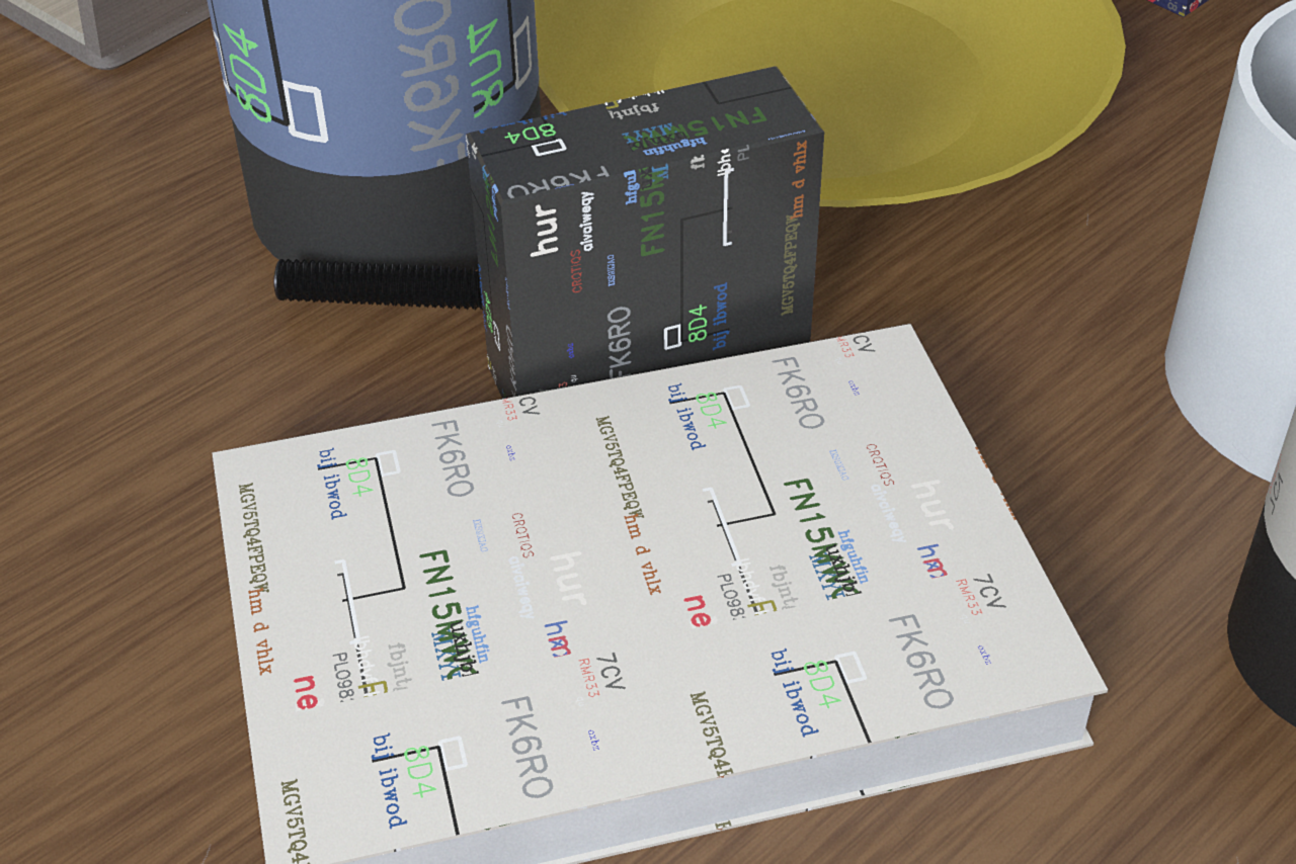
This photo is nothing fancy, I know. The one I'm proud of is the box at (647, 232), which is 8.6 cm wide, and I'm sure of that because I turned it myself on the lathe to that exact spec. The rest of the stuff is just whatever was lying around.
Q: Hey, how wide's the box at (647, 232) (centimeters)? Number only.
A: 8.6
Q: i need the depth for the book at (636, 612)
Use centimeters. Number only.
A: 41.8
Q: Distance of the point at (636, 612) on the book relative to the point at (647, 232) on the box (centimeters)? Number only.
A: 9.4
